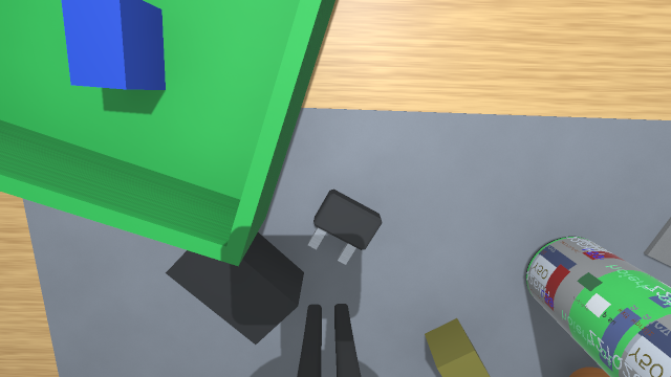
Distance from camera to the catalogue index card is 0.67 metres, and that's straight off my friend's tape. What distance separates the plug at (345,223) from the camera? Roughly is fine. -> 0.22 metres
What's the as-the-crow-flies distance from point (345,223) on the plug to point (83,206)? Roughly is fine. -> 0.13 metres
